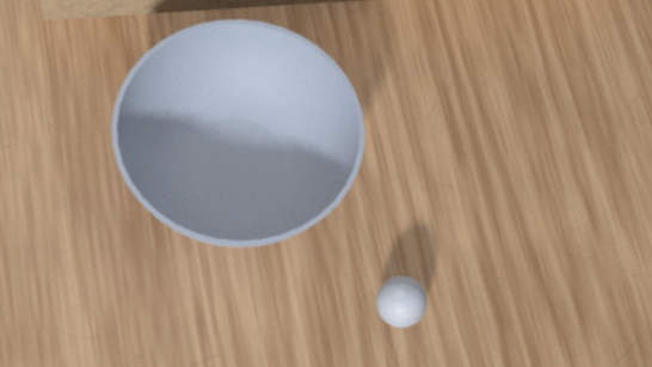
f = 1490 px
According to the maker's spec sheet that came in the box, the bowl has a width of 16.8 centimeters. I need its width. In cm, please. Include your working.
True size = 16.8 cm, as given
No estimate is needed, so the answer is 16.8 cm.
